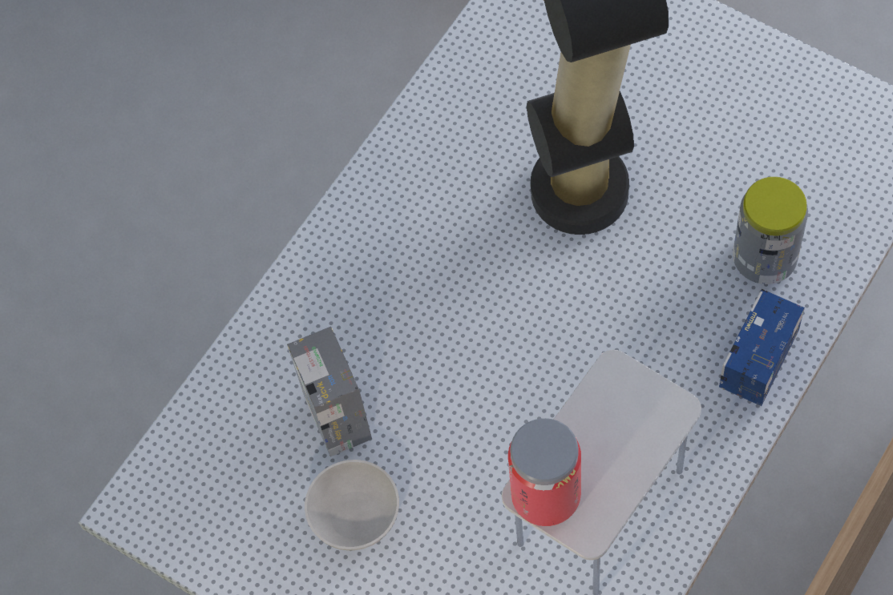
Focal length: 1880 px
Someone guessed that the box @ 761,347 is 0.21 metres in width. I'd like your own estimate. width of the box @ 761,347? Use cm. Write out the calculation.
Depth ~ 244.2 cm
Edge pixels: (738, 335), (785, 358)
Apparent span = sqrt((785 - 738)**2 + (358 - 335)**2) = 52 px
Real span = depth * apparent span / focal length = 244.2 * 52 / 1880 = 6.8 cm
